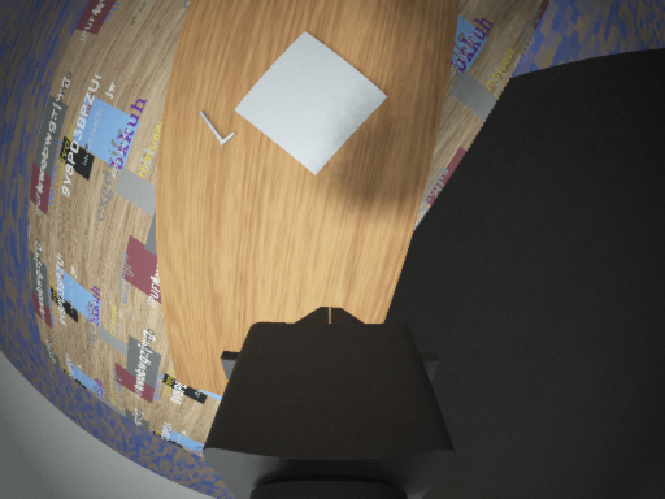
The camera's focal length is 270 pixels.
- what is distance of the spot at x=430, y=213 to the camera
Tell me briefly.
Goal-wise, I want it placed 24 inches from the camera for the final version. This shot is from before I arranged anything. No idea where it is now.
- Its depth is about 33.7 inches.
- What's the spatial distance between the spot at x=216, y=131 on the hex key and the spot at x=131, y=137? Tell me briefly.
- roughly 4.8 inches
